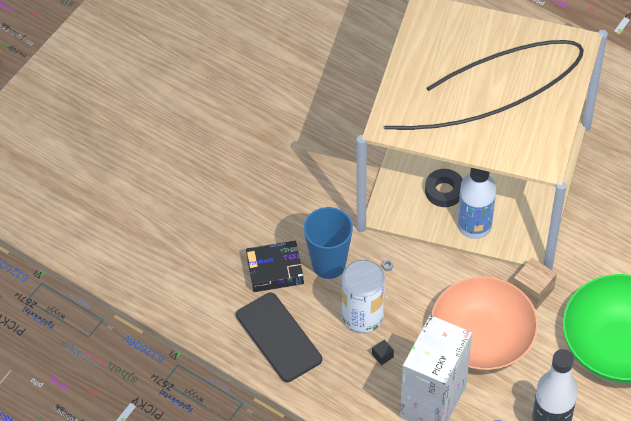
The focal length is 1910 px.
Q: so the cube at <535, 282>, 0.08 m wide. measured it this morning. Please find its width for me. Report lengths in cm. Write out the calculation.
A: True size = 8.0 cm, as given
So the width is 8.0 cm.
